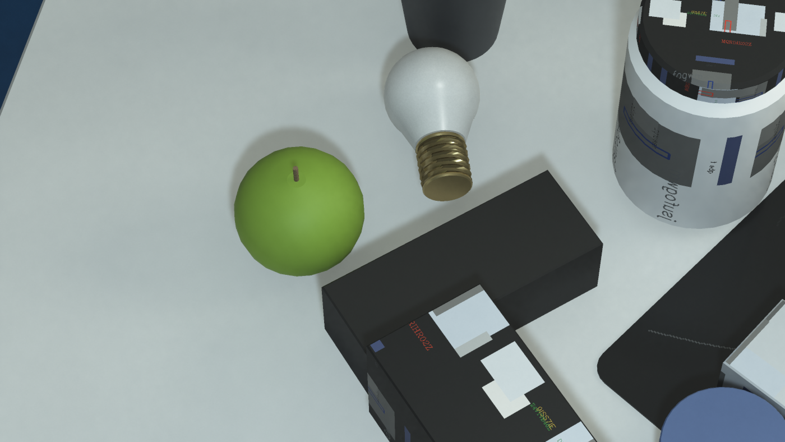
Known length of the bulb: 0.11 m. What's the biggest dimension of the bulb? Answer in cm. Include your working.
Real size ~ 11.0 cm, as given
No estimate is needed, so the answer is 11.0 cm.
